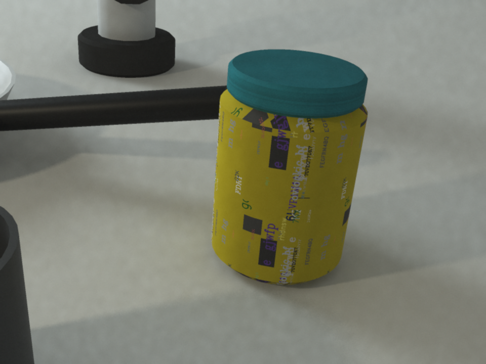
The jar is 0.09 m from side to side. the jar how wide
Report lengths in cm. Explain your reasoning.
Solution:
Actual span ≈ 9.0 cm (as stated)
No estimate is needed, so the answer is 9.0 cm.
